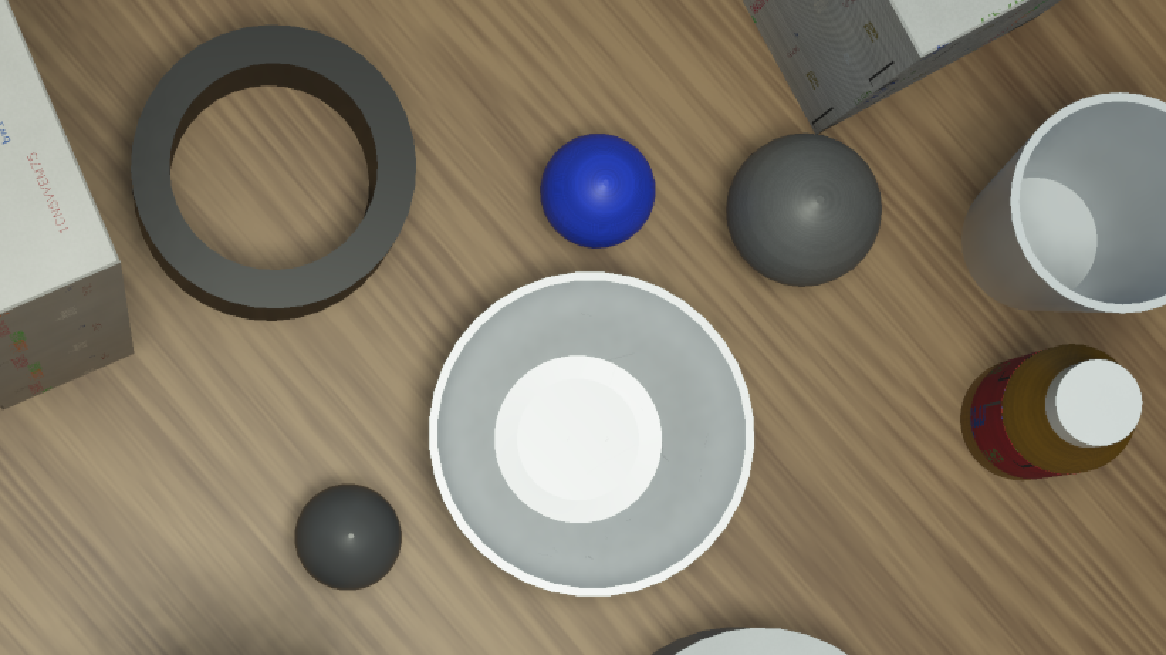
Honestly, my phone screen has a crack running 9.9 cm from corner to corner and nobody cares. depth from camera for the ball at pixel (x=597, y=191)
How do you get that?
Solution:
Actual size ≈ 4.2 cm
Opposite edges: (540, 191), (655, 191)
Size in pixels = 655 - 540 = 115 px
Focal length ≈ 3020 px
Depth = focal length * actual size / size in pixels = 3020 * 4.2 / 115 = 110.3 cm
